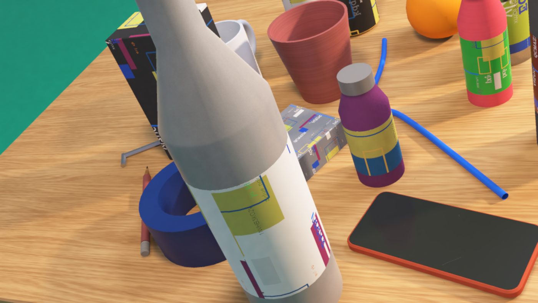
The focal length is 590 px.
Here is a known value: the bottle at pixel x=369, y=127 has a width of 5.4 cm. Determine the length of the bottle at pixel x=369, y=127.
14.7 cm
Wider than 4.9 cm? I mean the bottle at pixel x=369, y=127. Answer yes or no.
yes
